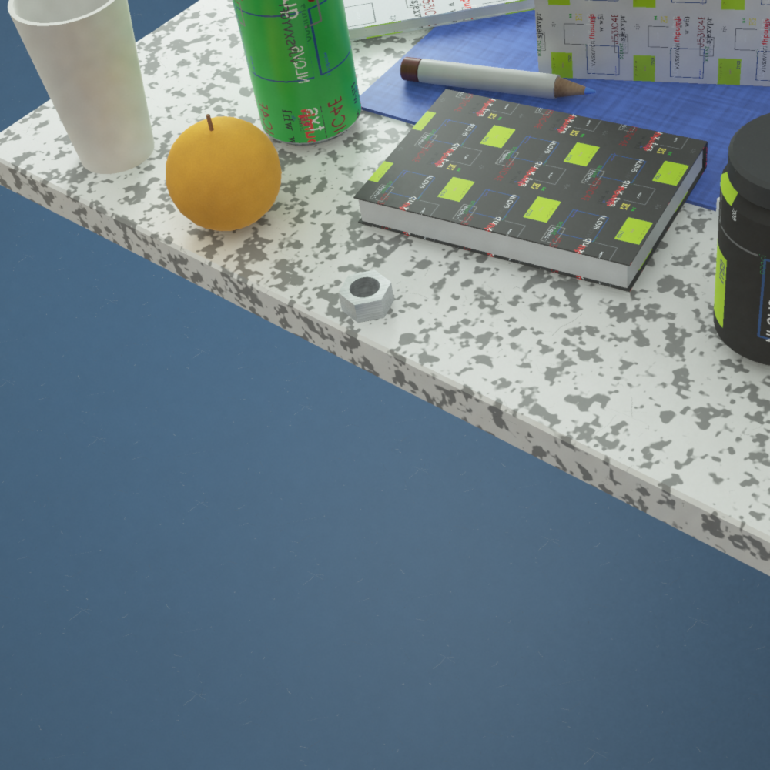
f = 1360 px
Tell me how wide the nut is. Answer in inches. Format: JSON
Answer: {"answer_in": 1.1}
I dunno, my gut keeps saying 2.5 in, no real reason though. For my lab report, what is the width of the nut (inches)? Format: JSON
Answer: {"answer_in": 1.1}
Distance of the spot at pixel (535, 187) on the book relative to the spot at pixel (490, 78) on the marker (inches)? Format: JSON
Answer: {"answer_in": 5.1}
